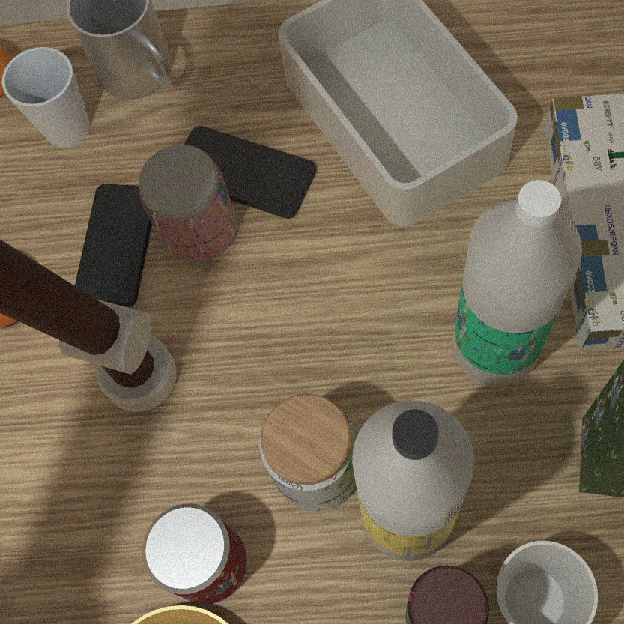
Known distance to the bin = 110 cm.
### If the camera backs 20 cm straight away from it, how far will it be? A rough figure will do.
130 cm

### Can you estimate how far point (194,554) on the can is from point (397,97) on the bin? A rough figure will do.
58 cm

